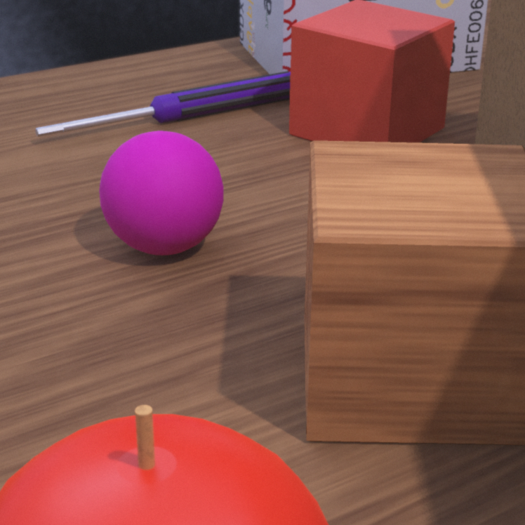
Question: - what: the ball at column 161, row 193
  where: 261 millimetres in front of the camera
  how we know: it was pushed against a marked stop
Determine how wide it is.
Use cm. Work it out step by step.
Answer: Depth = 26.1 cm (as stated)
Opposite edges: (100, 193), (223, 193)
Size in the image = 223 - 100 = 123 px
Focal length ~ 1090 px
Actual size = depth * size in the image / focal length = 26.1 * 123 / 1090 = 2.9 cm
